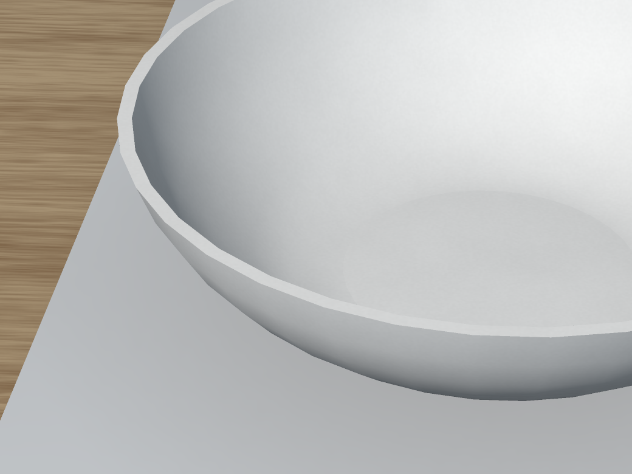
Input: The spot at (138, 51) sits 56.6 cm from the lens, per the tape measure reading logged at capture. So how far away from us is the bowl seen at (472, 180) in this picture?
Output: 48.5 cm.
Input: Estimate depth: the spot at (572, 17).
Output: 49.6 cm.
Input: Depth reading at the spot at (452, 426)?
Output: 41.7 cm.
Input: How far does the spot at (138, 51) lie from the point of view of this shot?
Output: 56.6 cm.
